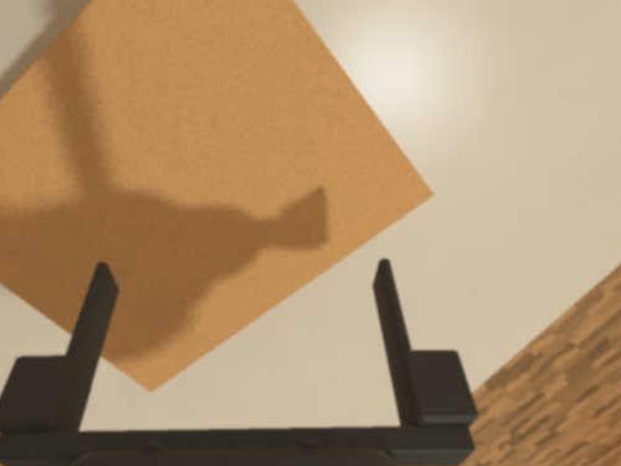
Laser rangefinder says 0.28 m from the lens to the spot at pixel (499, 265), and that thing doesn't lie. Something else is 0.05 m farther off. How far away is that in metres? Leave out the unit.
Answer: 0.33
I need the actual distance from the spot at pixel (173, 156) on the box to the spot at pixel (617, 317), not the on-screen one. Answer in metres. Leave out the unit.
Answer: 1.676
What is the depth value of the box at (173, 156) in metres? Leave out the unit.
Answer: 0.163
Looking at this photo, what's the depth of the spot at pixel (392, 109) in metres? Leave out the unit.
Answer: 0.226
